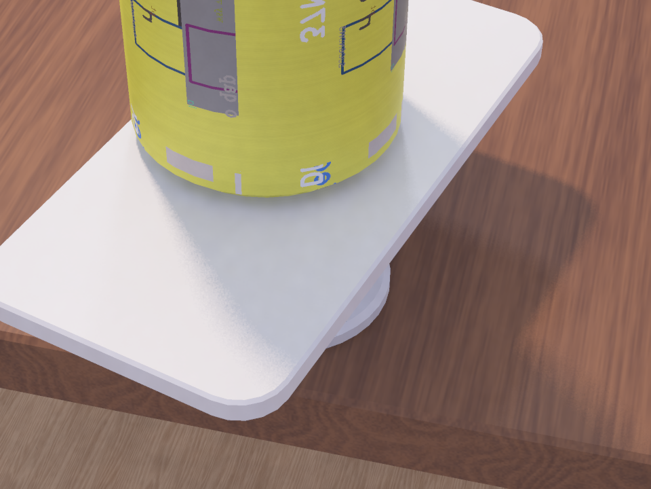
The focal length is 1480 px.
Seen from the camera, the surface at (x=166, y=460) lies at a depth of 145.4 cm.
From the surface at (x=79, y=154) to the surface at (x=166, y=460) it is 95.1 cm.
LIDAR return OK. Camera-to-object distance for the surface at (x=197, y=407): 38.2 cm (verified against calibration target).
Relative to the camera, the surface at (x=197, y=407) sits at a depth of 38.2 cm.
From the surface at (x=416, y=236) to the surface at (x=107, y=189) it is 12.2 cm.
